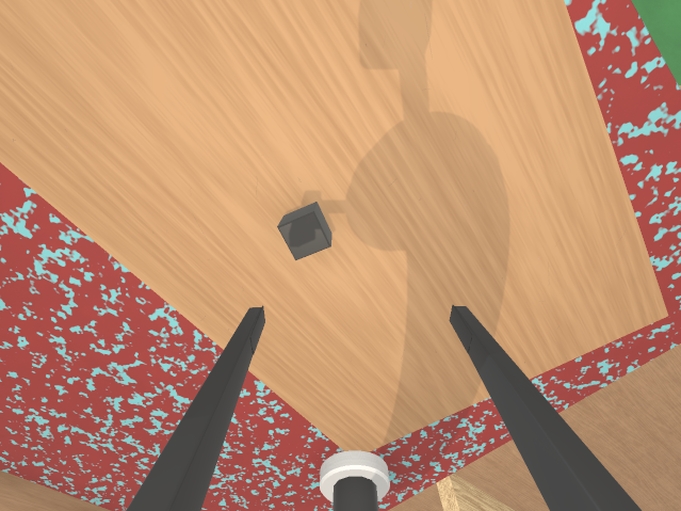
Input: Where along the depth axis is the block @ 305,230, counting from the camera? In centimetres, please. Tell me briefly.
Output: Looks like 21.2 cm.
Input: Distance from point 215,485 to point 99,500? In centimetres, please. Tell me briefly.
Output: Straight line: 17.6 cm.
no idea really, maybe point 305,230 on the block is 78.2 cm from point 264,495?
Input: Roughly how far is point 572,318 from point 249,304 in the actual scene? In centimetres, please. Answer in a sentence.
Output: The distance is about 31.1 cm.
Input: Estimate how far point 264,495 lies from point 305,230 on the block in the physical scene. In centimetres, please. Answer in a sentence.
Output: It comes to 41.5 cm.
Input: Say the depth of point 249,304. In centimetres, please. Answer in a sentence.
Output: The camera is 27.4 cm from point 249,304.
